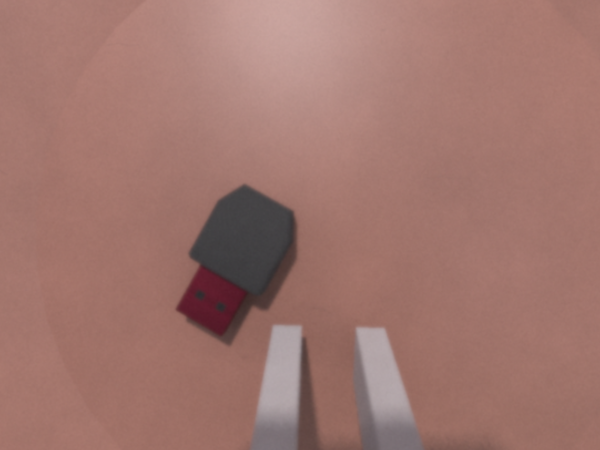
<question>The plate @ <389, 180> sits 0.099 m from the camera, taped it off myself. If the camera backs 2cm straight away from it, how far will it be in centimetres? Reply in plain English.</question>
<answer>Going by the figure you gave, it's 11.9cm.</answer>
